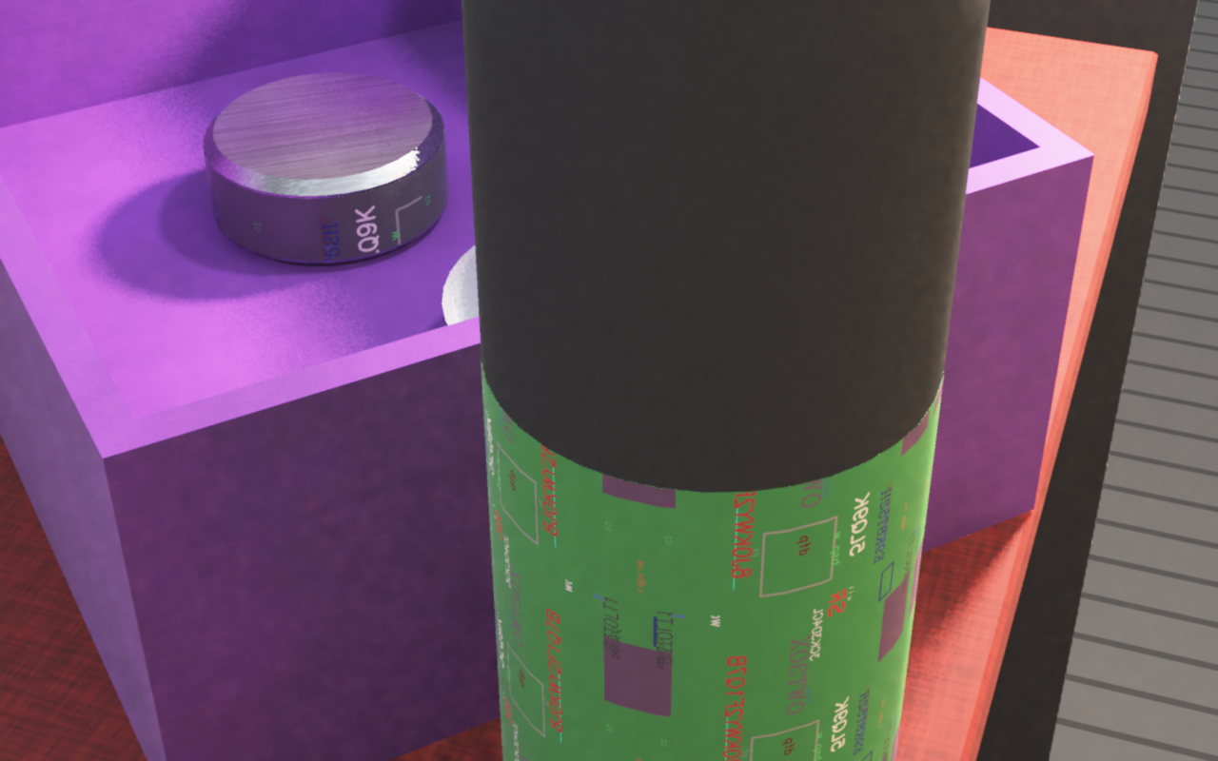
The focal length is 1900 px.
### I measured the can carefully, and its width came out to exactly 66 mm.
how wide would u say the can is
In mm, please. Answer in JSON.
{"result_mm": 66}

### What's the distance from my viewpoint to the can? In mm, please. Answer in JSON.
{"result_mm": 515}

